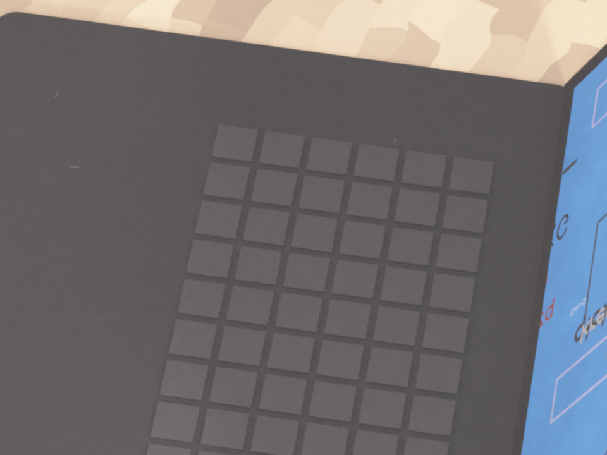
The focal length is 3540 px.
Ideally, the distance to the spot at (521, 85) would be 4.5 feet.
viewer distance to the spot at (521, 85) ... 4.7 feet
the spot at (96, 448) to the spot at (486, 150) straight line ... 0.7 feet
